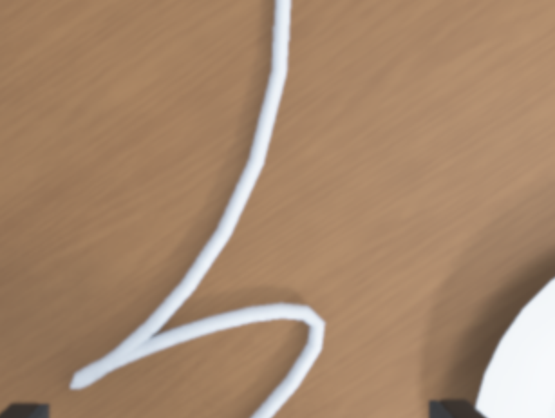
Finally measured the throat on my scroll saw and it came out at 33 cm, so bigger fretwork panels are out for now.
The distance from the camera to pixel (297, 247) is 28 cm.
